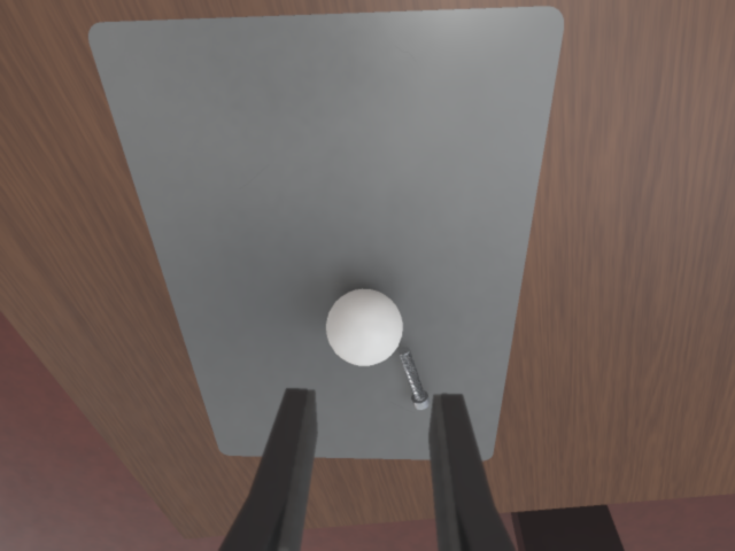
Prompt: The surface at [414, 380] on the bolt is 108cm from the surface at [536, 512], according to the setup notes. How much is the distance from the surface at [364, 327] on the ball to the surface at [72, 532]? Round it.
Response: 221cm

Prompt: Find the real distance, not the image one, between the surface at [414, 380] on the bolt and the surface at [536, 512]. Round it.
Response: 108cm

